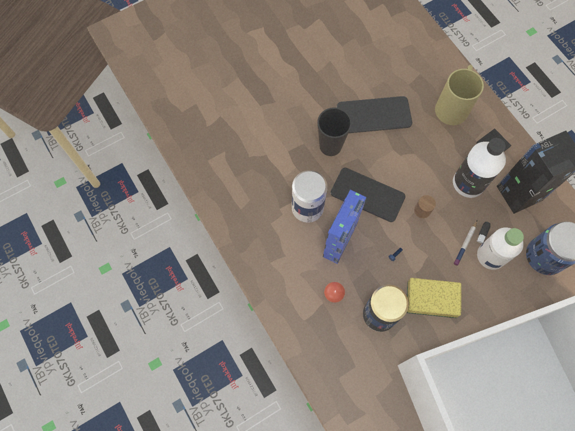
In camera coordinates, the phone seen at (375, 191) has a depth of 124 cm.
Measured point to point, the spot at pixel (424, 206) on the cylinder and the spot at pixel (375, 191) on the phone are 11 cm apart.
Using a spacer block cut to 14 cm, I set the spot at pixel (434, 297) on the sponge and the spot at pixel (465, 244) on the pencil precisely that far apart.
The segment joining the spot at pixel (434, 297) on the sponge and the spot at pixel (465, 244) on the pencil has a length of 14 cm.
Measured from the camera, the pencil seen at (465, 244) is 121 cm away.
